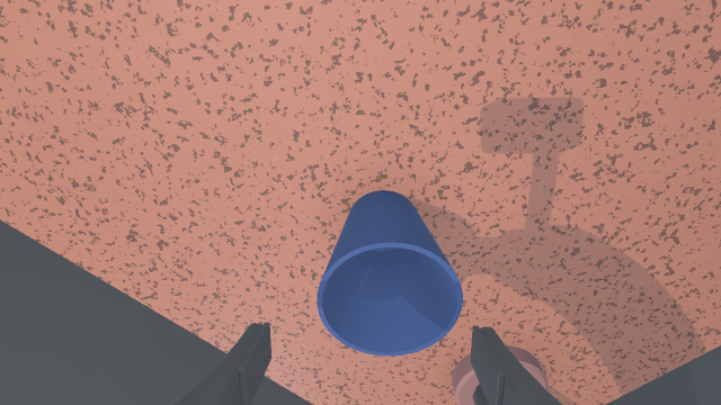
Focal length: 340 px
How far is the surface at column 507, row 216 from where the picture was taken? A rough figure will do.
The depth is 0.28 m.
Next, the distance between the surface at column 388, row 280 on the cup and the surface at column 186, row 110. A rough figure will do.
0.19 m or so.
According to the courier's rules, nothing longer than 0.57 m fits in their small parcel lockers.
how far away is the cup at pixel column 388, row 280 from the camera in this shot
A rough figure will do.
Around 0.26 m.
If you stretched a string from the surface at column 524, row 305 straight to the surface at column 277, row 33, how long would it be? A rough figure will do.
It comes to 0.3 m.
